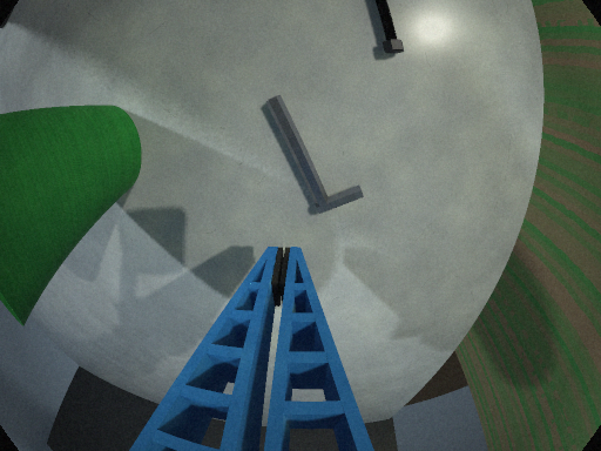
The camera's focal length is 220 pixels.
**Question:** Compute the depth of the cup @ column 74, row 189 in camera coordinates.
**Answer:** 5.7 centimetres or so.

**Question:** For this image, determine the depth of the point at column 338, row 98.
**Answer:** Close to 9.7 centimetres.

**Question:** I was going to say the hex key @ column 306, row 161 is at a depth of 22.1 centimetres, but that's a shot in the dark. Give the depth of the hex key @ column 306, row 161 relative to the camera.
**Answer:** It's 10.7 centimetres away.

